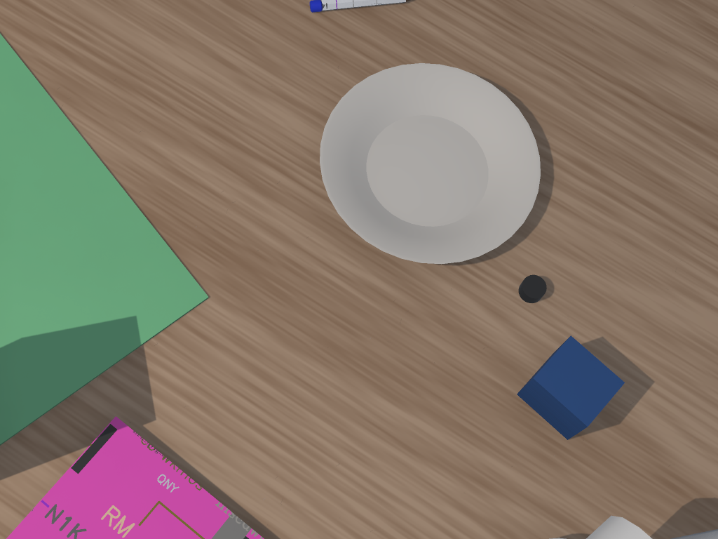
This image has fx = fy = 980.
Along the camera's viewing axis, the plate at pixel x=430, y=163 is 780 mm out.
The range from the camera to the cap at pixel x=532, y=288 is 741 mm.
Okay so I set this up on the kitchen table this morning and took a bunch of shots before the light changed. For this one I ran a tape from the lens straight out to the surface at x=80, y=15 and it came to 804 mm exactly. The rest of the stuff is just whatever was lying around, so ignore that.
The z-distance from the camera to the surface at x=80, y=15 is 804 mm.
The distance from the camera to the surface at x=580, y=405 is 674 mm.
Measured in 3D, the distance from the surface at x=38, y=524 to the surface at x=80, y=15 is 407 mm.
